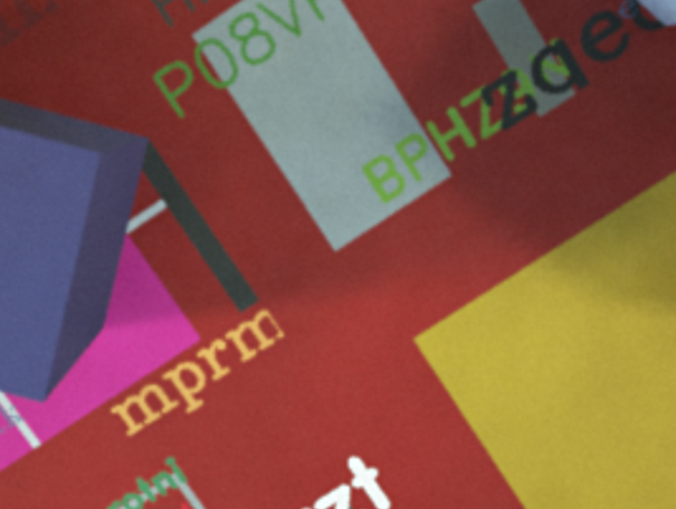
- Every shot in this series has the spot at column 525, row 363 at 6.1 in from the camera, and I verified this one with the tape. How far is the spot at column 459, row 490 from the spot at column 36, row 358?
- around 2.8 in
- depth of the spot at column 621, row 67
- around 5.9 in
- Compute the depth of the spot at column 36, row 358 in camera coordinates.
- around 4.5 in
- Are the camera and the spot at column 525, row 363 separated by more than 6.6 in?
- no
